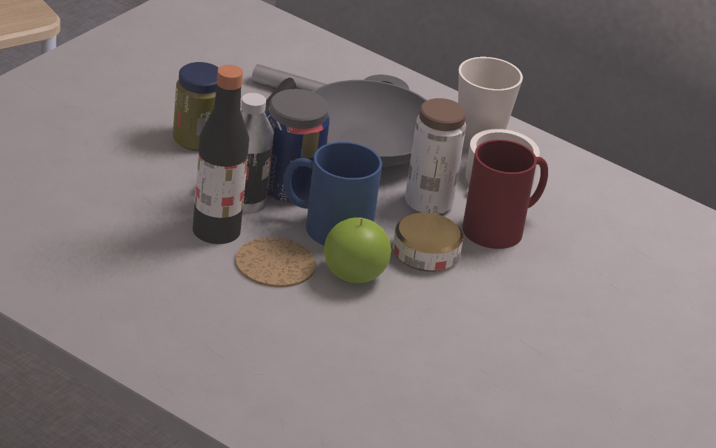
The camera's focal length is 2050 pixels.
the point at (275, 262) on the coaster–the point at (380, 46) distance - 2.7 ft
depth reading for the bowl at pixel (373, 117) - 9.2 ft
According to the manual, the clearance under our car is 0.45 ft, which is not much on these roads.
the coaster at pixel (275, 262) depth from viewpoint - 8.2 ft
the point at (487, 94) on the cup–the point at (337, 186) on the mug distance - 1 ft
